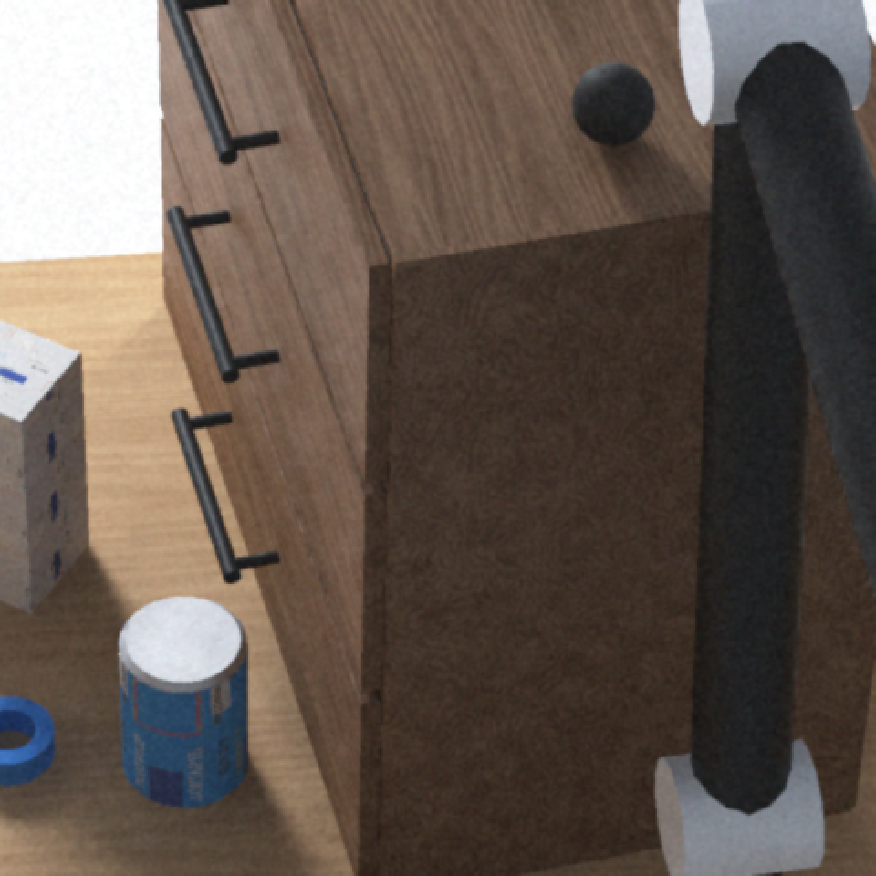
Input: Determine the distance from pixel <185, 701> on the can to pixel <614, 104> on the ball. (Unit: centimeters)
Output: Close to 49 cm.
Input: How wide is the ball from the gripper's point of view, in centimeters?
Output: Roughly 4 cm.
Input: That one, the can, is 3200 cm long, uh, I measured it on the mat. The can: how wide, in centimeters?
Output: Just about 7 cm.
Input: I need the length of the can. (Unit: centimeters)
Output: About 13 cm, going by the photo. Is 3200 cm a typo?
